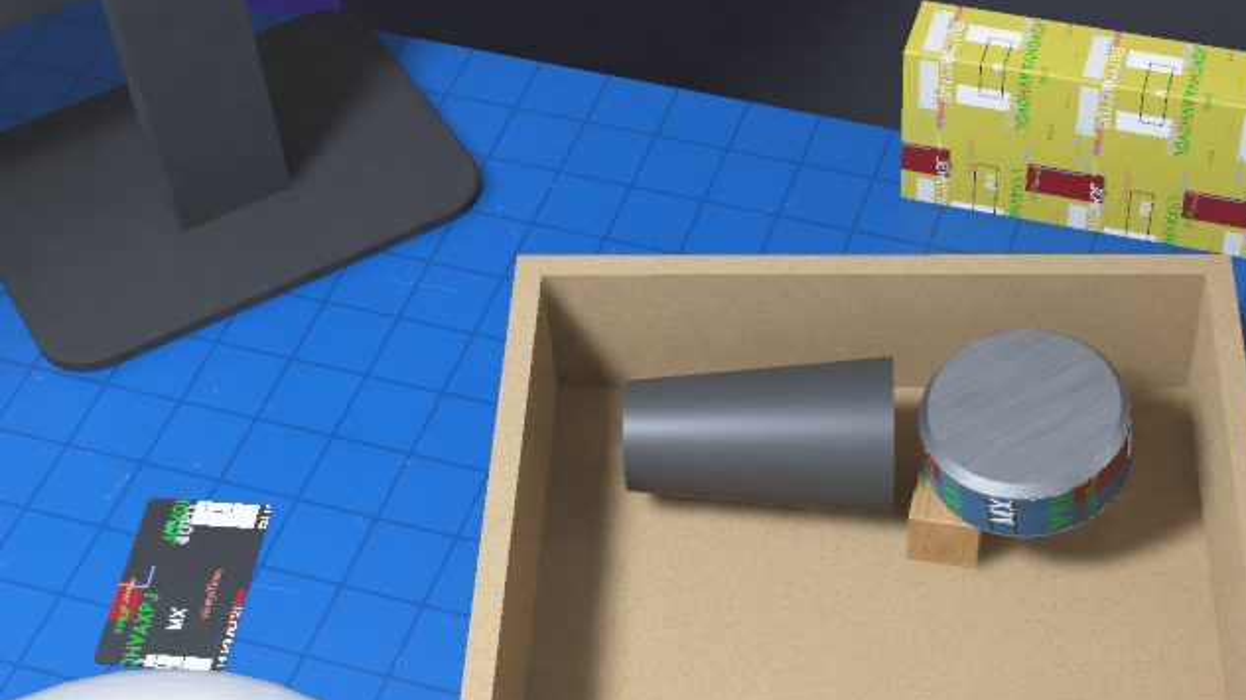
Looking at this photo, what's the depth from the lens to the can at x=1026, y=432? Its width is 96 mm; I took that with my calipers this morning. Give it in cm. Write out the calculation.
Physical span ≈ 9.6 cm (from the question)
Edge pixels: (921, 432), (1130, 432)
Span in pixels = 1130 - 921 = 209 px
Focal length ≈ 2370 px
Distance = focal length * physical span / span in pixels = 2370 * 9.6 / 209 = 108.9 cm
